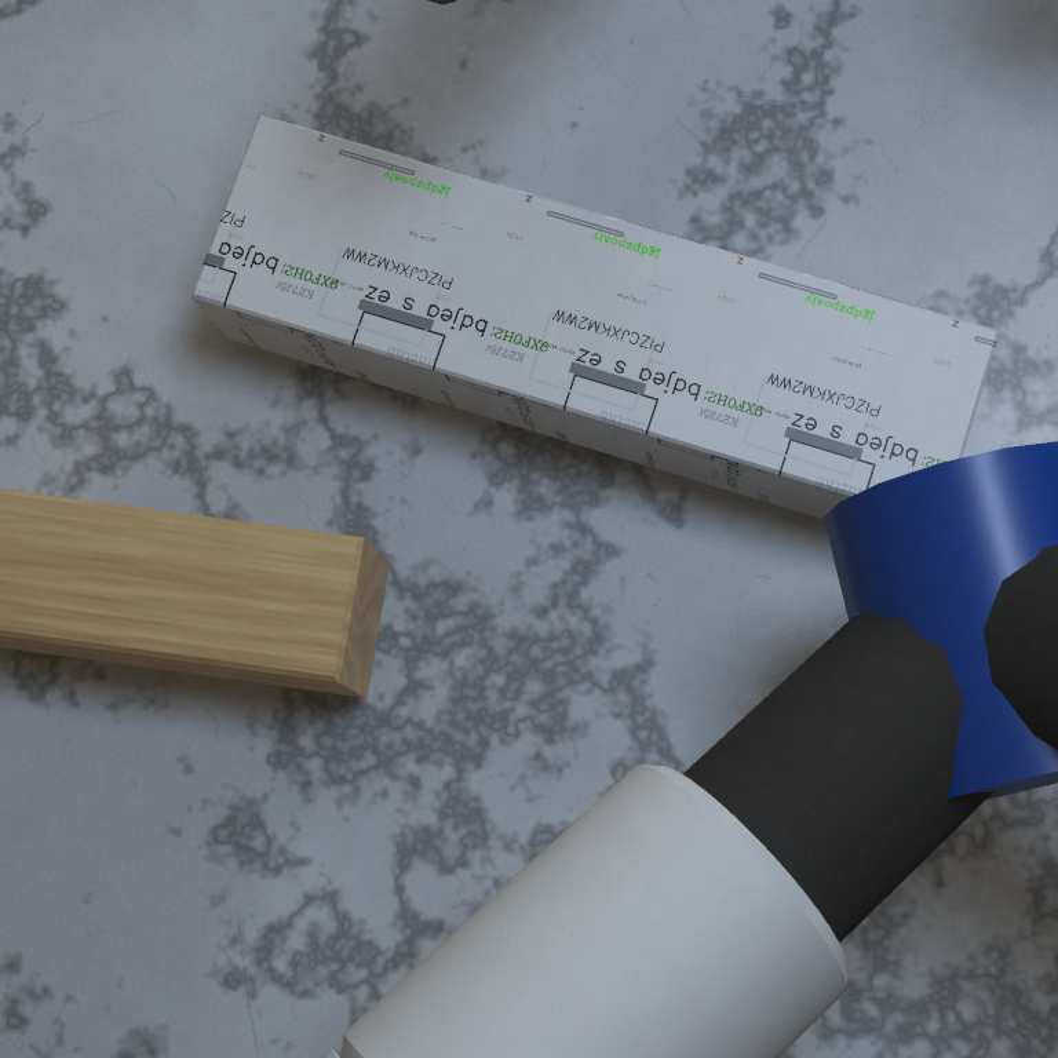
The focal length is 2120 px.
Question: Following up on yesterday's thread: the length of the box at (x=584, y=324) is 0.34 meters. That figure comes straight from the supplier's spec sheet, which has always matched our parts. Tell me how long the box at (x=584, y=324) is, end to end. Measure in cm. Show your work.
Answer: Physical size = 34.0 cm (as stated)
There's nothing to calculate: the length is 34.0 cm.
